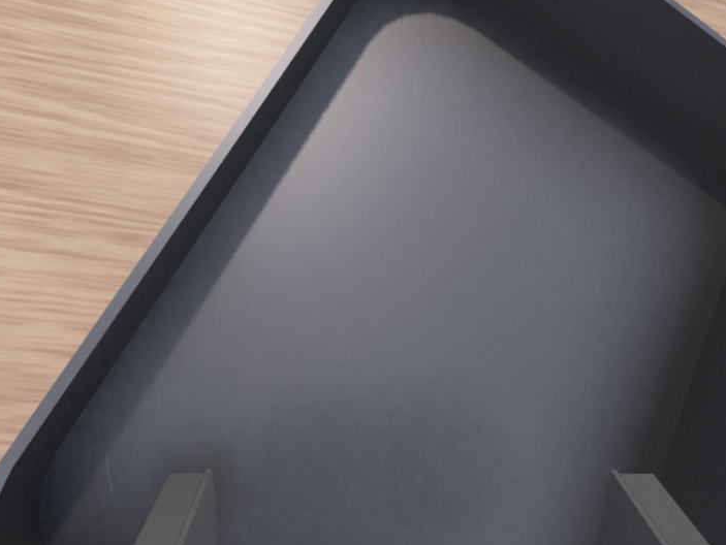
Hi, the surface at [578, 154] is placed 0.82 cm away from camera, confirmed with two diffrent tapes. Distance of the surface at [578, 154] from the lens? About 17.1 cm, going by the photo. Is 0.82 cm a typo?
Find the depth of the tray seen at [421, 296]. 14.9 cm
